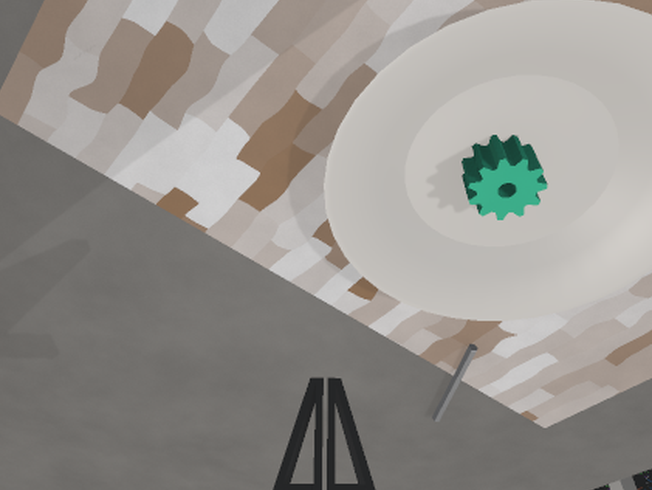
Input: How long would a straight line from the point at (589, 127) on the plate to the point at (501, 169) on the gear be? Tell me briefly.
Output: Around 4.6 centimetres, point to point.
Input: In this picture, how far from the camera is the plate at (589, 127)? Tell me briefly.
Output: Maybe 23.3 centimetres.
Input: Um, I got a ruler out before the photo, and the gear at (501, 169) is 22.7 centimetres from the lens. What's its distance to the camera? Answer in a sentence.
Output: You said it's 22.7 centimetres.
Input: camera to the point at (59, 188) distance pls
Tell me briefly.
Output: 27.6 centimetres from the camera.
